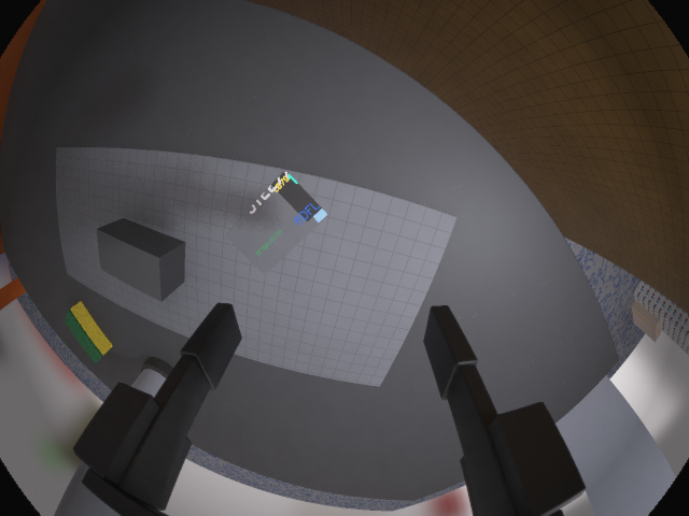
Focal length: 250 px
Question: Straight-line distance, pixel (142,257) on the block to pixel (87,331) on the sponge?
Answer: 0.313m or so.

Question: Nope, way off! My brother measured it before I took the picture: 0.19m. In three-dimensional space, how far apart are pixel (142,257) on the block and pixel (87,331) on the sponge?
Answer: Straight line: 0.19m.

